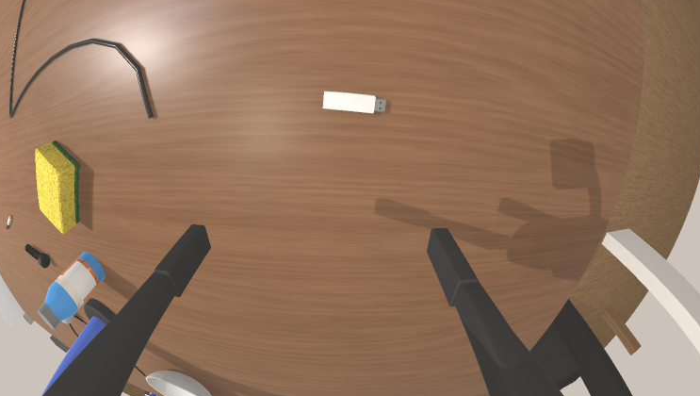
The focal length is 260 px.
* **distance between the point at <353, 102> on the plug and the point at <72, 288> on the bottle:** 0.359 meters
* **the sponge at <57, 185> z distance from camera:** 0.136 meters
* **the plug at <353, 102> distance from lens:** 0.15 meters
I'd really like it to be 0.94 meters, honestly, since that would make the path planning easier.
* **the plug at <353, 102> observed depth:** 0.15 meters
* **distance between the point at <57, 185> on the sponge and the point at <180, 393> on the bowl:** 0.468 meters
